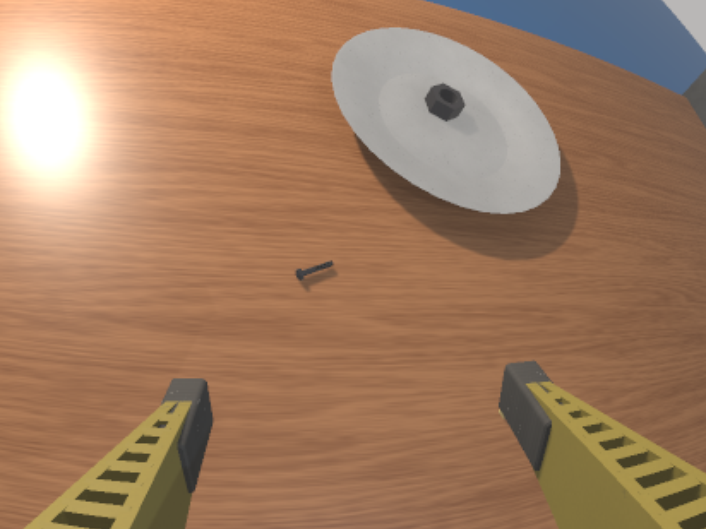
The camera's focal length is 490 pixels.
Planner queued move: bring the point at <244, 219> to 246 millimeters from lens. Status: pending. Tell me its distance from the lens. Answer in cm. about 33.3 centimetres
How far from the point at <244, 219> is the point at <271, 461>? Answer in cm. about 16.2 centimetres
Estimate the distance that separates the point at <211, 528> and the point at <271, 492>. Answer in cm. about 4 centimetres
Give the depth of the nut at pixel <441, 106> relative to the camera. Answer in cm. about 43.9 centimetres
